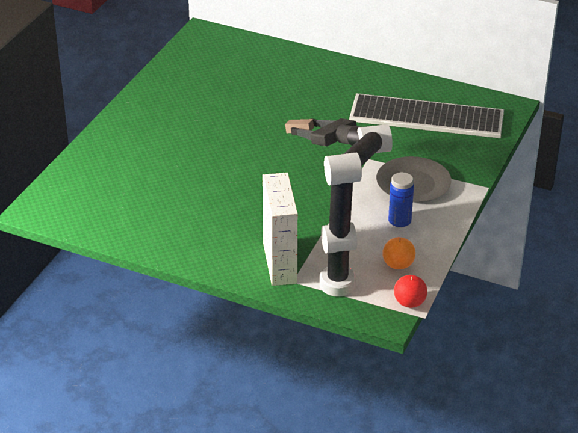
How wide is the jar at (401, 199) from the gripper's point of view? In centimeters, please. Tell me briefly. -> For the jar at (401, 199), the width is 6 centimetres.
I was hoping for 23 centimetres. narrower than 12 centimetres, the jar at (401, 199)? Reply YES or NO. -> YES
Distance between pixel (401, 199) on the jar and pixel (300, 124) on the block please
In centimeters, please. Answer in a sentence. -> The Euclidean distance from pixel (401, 199) on the jar to pixel (300, 124) on the block measures 34 centimetres.
